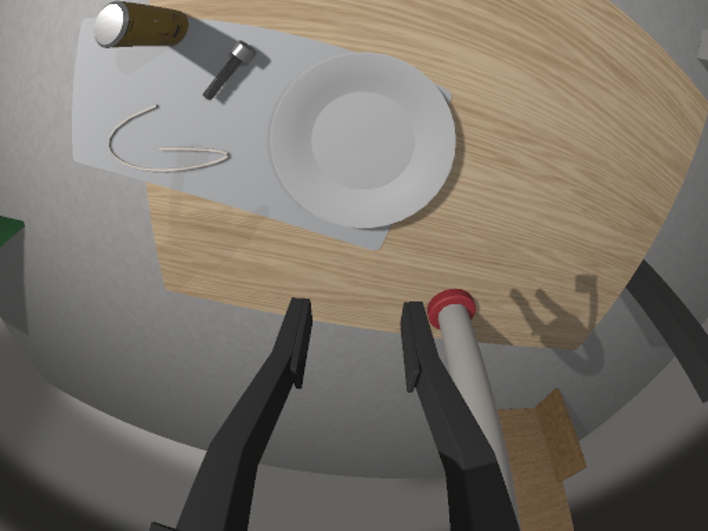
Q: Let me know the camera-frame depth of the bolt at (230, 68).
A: 12 inches
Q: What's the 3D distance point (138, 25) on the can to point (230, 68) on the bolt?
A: 5 inches
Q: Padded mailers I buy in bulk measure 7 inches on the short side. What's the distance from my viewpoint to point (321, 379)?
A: 82 inches
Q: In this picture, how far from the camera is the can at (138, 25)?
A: 7 inches
